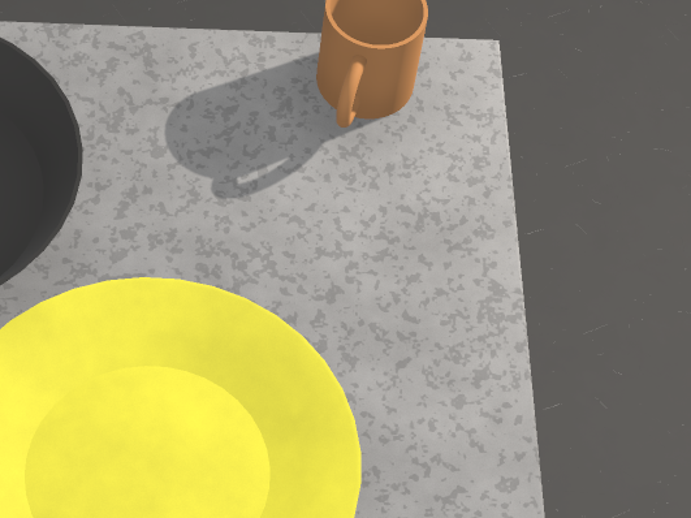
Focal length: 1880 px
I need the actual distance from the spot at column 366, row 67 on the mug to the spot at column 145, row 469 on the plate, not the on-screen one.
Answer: 0.319 metres.
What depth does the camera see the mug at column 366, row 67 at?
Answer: 1.287 metres.
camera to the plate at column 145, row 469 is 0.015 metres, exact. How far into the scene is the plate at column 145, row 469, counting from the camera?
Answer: About 1.167 metres, going by the photo. Is 0.015 metres a typo?
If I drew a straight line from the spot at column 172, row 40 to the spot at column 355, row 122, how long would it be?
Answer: 0.147 metres.
